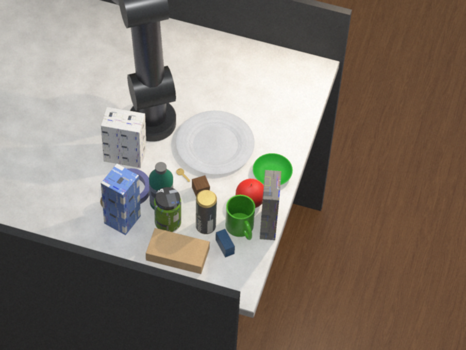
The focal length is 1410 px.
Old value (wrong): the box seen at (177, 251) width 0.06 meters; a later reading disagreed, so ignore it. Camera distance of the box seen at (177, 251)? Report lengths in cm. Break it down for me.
True span ≈ 8.6 cm
Edges: (173, 266), (181, 234)
Span in pixels = sqrt((181 - 173)^2 + (266 - 234)^2) = 33 px
Distance from the camera = focal length * true span / span in pixels = 1410 * 8.6 / 33 = 367.5 cm
